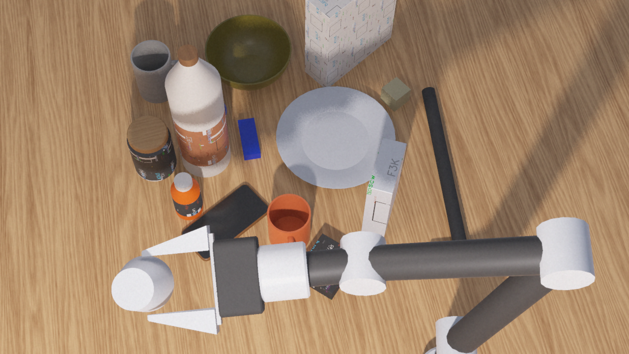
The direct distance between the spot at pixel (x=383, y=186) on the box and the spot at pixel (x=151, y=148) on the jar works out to 39.5 centimeters.
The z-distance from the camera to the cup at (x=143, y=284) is 109.9 centimeters.
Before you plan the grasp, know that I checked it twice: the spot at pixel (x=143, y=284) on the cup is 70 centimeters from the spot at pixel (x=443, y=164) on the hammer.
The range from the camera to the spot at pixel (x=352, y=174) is 165.1 centimeters.
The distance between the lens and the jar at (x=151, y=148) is 155.2 centimeters.
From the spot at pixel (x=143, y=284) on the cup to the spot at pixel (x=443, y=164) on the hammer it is 70 centimeters.
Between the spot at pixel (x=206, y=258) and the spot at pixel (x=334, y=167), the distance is 29.2 centimeters.
